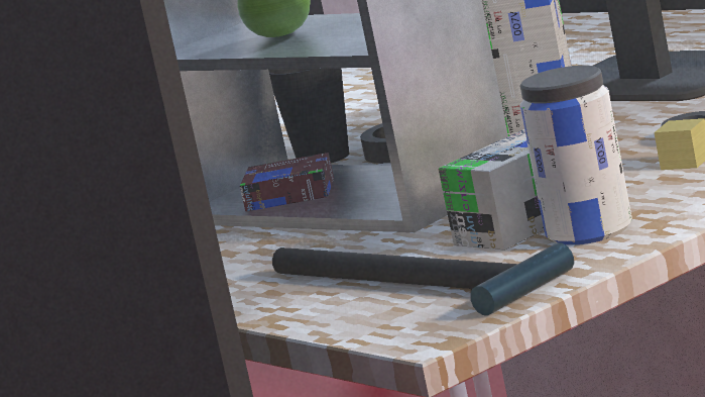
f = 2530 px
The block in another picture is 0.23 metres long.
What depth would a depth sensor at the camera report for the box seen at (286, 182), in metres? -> 2.59
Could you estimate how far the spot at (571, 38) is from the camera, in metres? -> 3.14
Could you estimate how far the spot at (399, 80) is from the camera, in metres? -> 2.42
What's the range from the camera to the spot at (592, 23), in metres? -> 3.2
